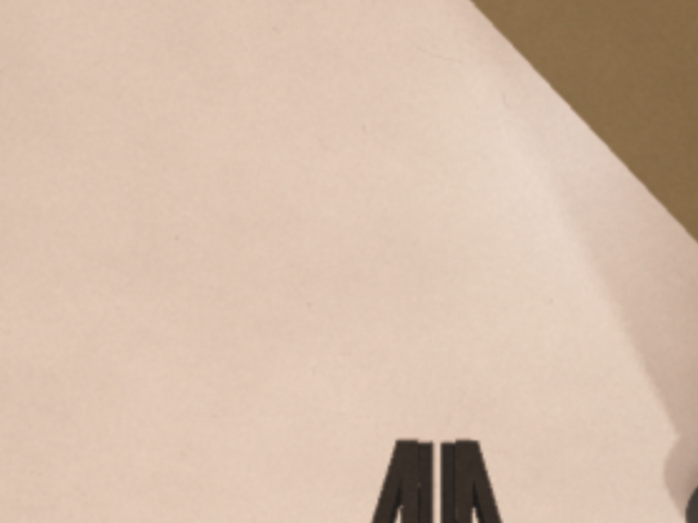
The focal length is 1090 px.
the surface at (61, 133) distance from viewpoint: 11.2 in
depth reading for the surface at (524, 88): 10.4 in
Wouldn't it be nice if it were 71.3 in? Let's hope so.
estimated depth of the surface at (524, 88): 10.4 in
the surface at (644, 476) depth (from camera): 15.1 in
